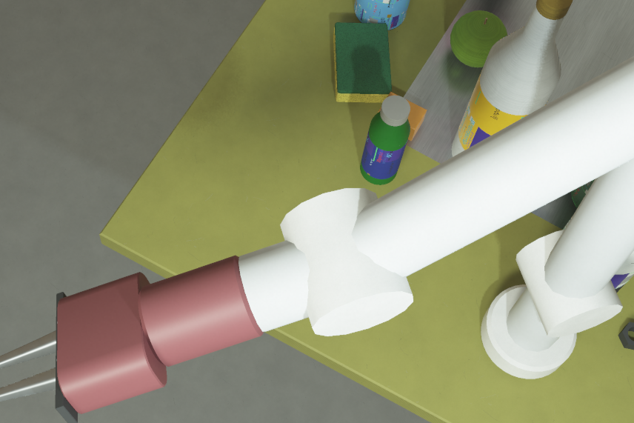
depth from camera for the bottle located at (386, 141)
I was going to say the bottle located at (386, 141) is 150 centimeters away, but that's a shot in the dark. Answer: ~108.5 centimeters.
